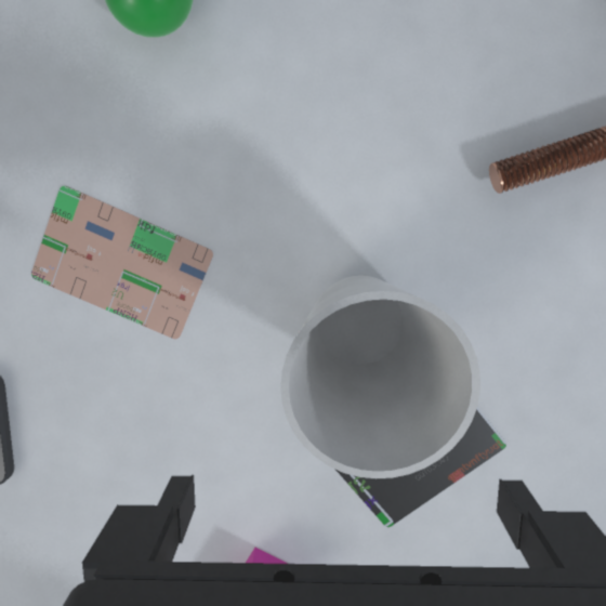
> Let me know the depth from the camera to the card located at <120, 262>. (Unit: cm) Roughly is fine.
29 cm
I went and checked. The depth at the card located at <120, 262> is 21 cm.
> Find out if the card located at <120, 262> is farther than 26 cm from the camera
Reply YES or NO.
NO
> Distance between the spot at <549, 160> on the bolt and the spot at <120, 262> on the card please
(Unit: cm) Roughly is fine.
16 cm
